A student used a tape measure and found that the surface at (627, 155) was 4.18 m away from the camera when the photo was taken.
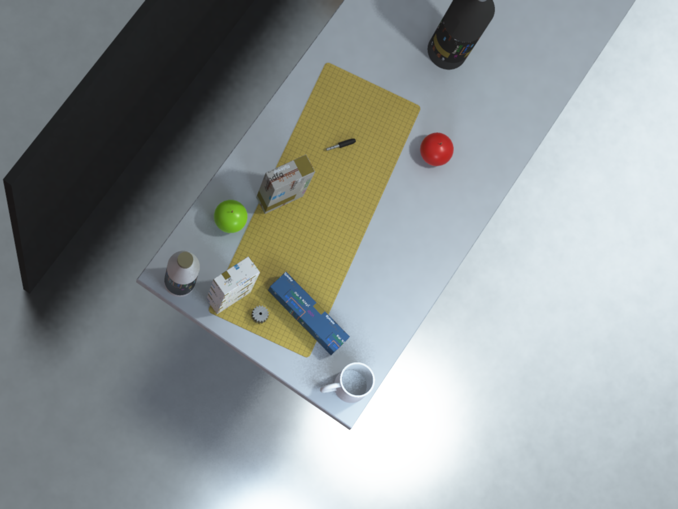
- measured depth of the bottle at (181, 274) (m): 2.85
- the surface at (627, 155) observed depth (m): 4.18
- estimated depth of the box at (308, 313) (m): 2.99
